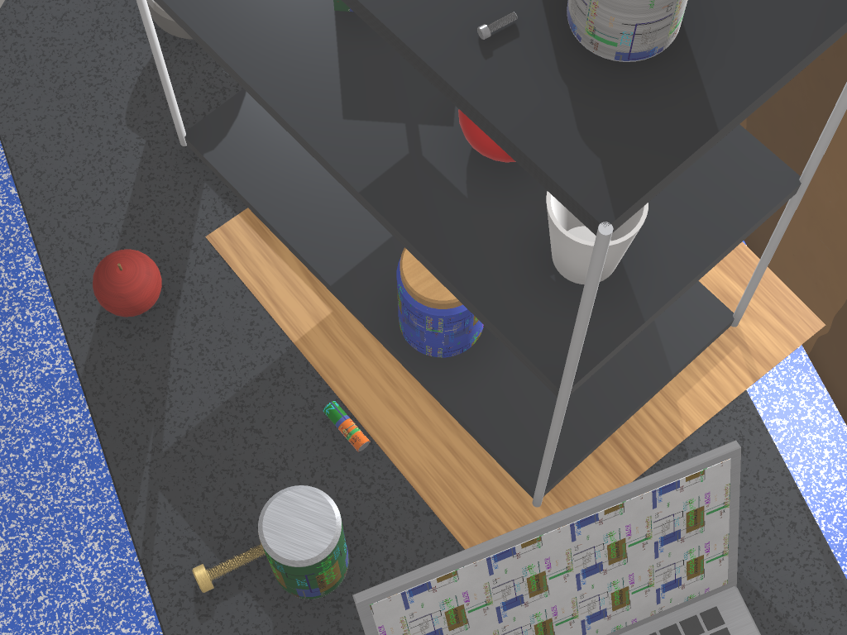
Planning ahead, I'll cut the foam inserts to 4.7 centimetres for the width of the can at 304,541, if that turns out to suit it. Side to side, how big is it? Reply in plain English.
The can at 304,541 has a width of 6.2 centimetres.
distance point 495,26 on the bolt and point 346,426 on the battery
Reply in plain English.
A string stretched from point 495,26 on the bolt to point 346,426 on the battery would measure 53.2 centimetres.
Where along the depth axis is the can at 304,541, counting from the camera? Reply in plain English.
The can at 304,541 is at a depth of 111.3 centimetres.
